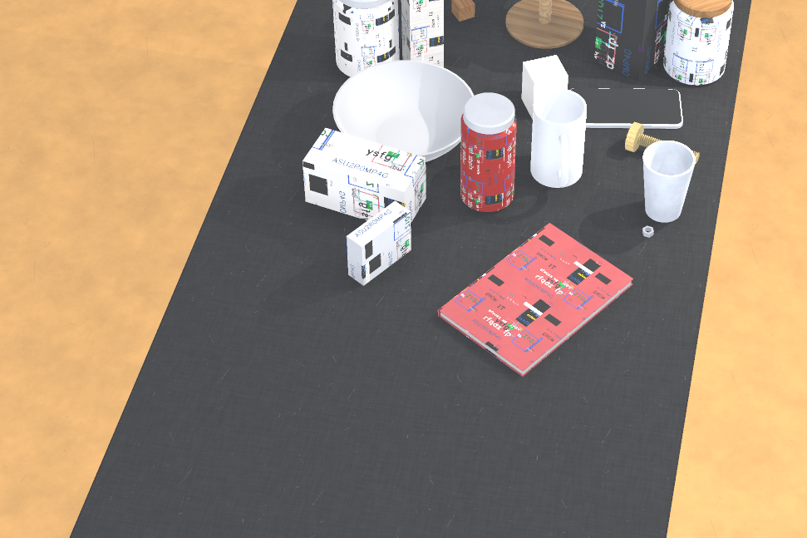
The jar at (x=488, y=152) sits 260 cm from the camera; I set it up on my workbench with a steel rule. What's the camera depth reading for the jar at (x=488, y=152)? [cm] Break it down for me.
Depth ≈ 260.0 cm (as stated)
There's nothing to calculate: the depth is 260.0 cm.
